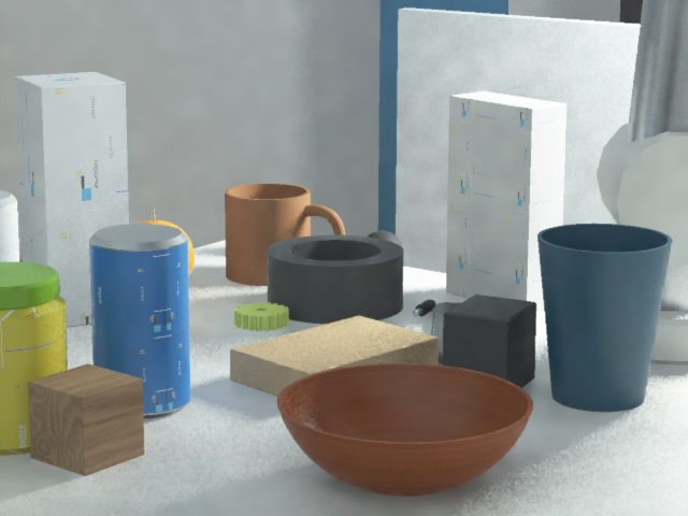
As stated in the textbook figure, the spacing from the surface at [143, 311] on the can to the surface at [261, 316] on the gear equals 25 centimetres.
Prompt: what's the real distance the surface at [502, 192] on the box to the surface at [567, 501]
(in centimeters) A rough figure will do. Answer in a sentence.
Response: It comes to 47 centimetres.

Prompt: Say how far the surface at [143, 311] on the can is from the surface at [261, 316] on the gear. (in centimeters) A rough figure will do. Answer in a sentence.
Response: It comes to 25 centimetres.

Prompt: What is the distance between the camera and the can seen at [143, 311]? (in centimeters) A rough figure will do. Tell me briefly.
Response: 120 centimetres.

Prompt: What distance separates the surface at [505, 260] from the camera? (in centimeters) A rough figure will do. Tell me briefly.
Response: Depth: 150 centimetres.

